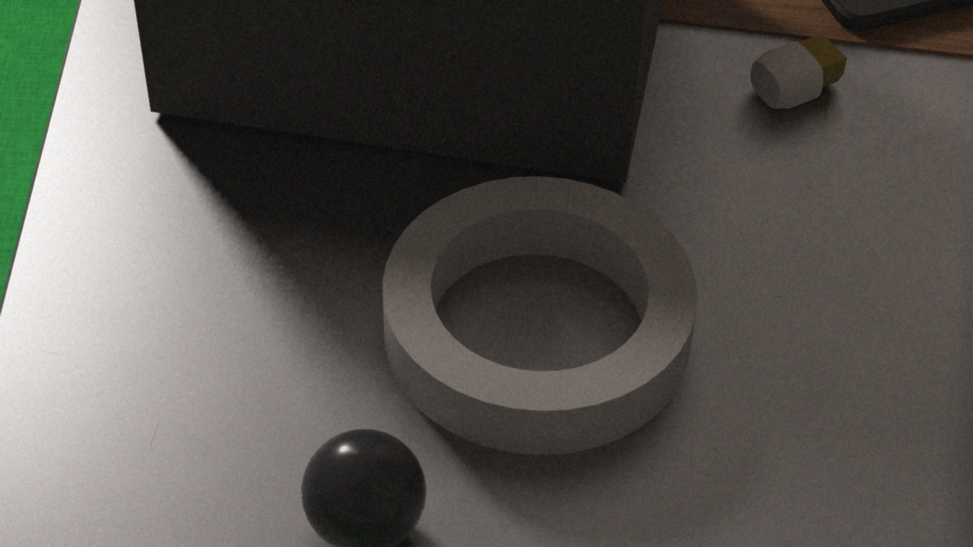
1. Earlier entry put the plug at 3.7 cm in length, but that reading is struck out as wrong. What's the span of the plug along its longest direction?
3.8 cm
